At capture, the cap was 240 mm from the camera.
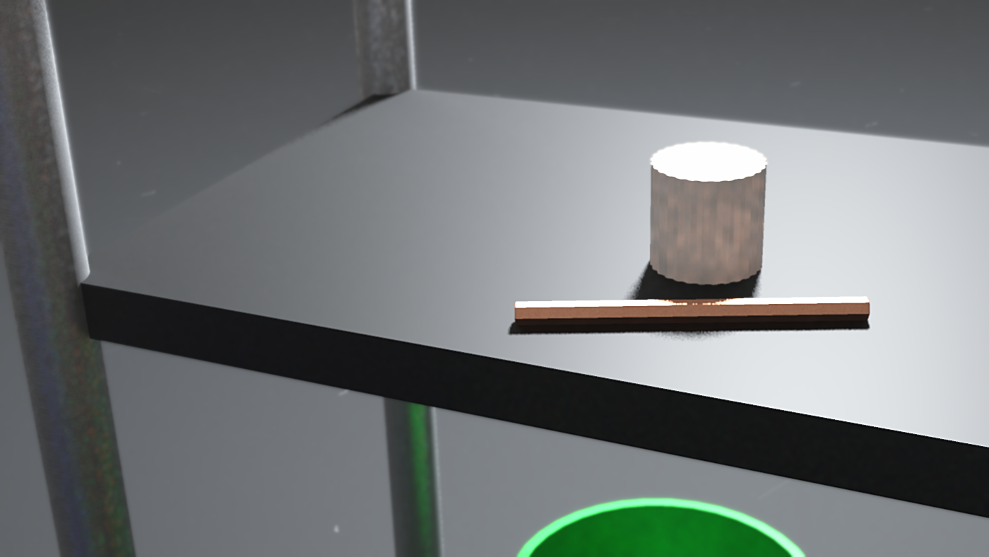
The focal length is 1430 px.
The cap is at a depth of 240 mm.
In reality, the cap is 19 mm wide.
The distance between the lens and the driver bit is 230 mm.
